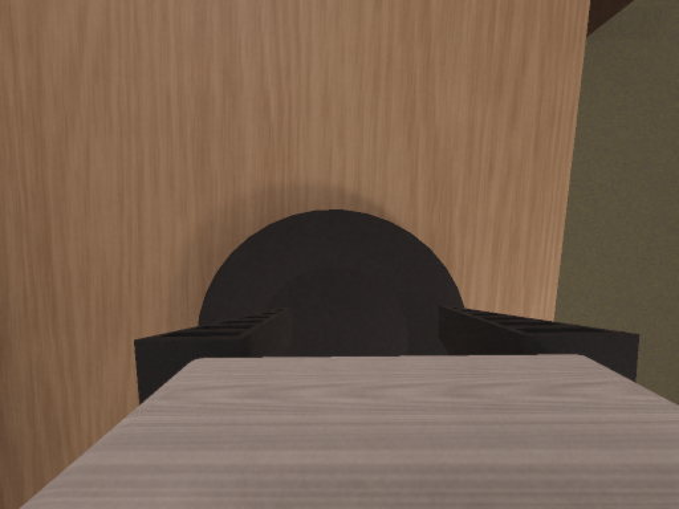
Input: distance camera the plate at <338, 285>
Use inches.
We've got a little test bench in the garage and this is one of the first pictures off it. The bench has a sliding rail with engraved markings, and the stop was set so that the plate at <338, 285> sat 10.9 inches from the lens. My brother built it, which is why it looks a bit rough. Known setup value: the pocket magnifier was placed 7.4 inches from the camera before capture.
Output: 10.9
